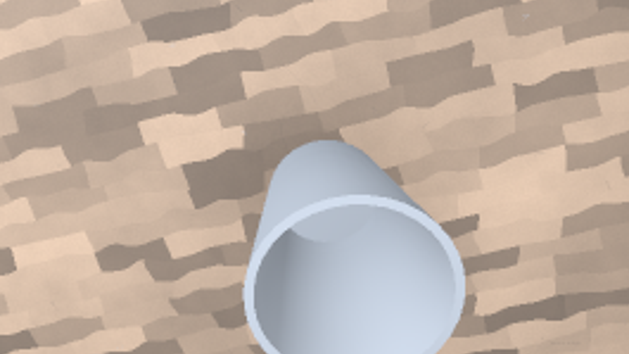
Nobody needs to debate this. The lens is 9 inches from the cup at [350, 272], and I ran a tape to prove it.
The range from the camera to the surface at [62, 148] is 9 inches.
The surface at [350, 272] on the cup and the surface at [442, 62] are 3 inches apart.
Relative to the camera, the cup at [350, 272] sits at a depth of 9 inches.
